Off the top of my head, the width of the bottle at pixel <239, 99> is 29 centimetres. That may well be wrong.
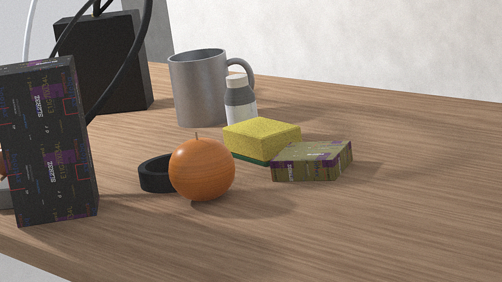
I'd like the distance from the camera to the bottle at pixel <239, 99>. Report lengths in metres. 1.56 meters
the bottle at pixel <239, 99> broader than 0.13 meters No
